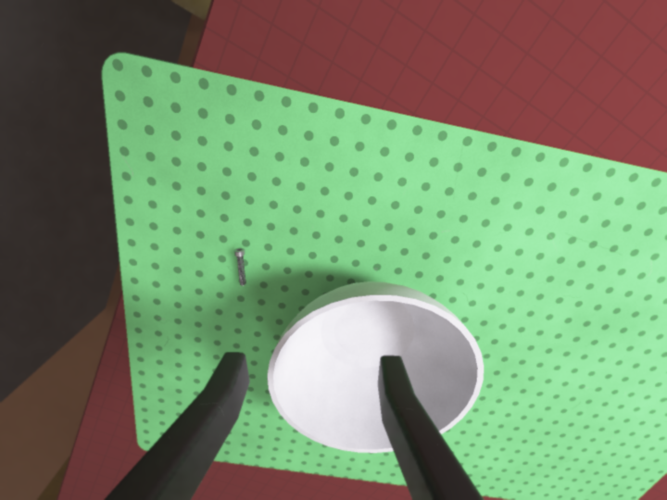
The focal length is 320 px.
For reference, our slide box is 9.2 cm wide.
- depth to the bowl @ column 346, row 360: 22.1 cm
